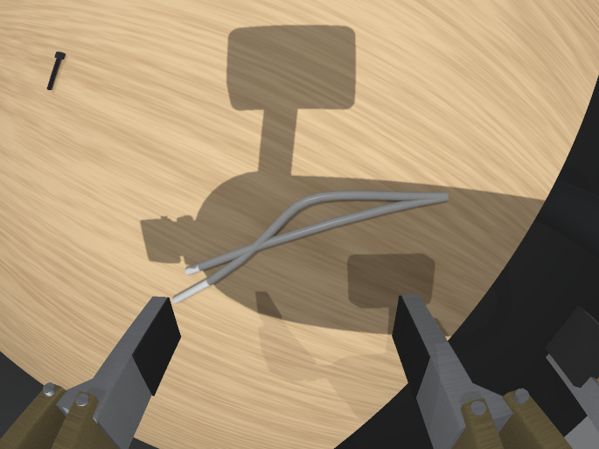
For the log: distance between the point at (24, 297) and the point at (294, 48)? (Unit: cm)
38.8 cm
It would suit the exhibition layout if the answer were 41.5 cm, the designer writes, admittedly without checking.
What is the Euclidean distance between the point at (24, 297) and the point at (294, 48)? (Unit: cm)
38.8 cm
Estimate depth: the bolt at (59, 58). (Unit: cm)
15.6 cm
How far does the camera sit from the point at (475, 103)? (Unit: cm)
17.2 cm
